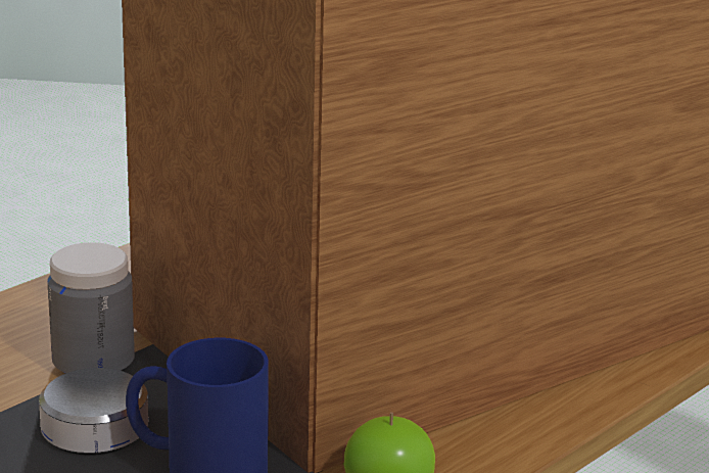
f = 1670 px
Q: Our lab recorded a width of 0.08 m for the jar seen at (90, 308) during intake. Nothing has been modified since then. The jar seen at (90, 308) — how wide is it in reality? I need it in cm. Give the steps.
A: Real span = 8.0 cm (from the question)
So the width is 8.0 cm.
